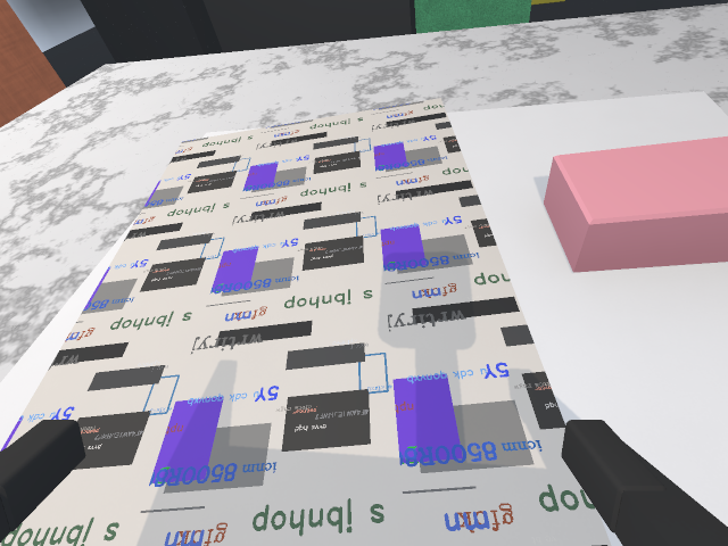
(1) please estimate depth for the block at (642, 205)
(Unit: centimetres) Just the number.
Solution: 14.9
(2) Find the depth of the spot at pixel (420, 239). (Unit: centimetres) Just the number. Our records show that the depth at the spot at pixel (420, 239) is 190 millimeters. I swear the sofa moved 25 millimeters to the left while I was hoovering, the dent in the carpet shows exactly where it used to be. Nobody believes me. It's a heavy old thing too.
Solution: 19
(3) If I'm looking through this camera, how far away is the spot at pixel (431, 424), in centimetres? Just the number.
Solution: 12.9
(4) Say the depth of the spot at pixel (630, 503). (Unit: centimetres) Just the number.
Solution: 6.1
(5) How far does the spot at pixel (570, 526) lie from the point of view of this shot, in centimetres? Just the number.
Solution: 10.5
